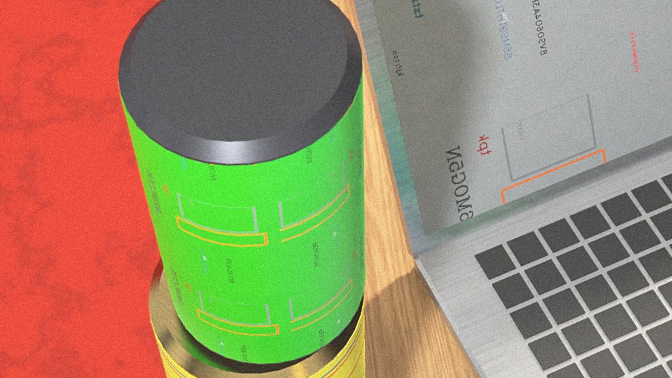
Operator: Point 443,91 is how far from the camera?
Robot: 26.5 inches
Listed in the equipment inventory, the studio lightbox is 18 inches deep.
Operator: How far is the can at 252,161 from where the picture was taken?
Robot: 13.6 inches
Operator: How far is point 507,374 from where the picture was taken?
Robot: 26.3 inches
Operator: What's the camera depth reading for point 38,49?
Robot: 68.4 inches
